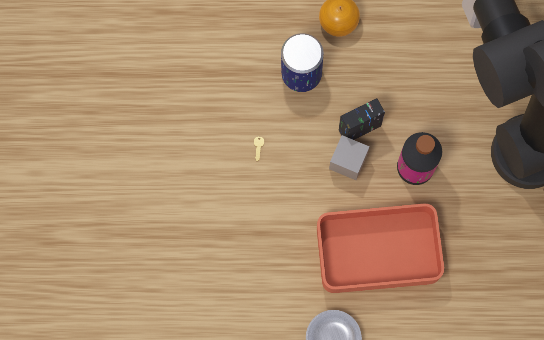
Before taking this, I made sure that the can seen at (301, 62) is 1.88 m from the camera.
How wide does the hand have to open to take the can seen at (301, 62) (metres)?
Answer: Around 0.07 m
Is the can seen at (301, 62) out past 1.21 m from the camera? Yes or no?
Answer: Yes
